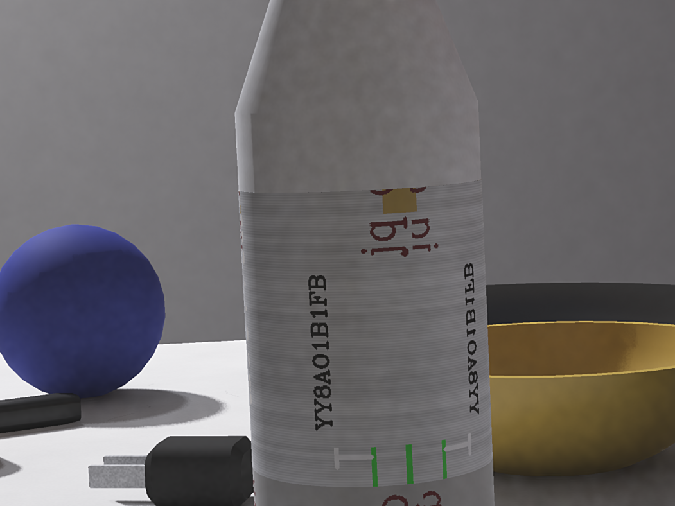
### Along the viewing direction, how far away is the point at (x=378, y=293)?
~12.8 inches

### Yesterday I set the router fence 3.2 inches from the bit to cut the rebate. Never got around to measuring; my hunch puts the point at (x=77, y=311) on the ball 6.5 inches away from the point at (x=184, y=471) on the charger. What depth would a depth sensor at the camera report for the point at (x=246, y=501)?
~18.9 inches

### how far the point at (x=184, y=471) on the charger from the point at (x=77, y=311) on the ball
~6.9 inches

